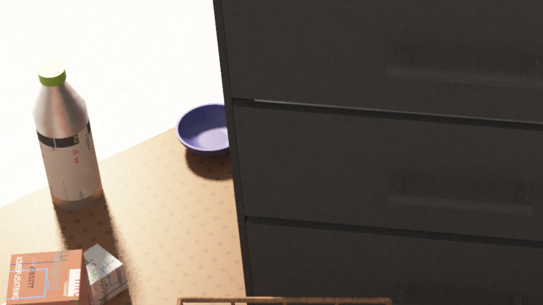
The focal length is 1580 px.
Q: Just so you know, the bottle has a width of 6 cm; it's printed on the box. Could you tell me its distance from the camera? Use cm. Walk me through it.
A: Physical size ≈ 6.0 cm, as given
Edges: (38, 140), (91, 129)
Size in pixels = √((91 − 38)² + (140 − 129)²) = 54 px
Distance from the camera = focal length × physical size ÷ size in pixels = 1580 × 6.0 ÷ 54 = 175.6 cm
